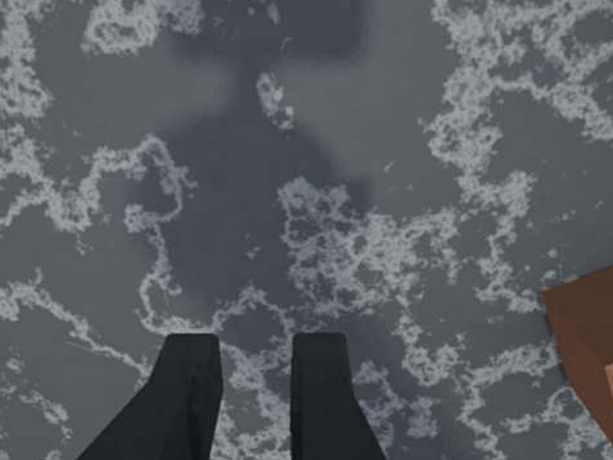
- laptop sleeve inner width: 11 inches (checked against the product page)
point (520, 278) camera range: 8.5 inches
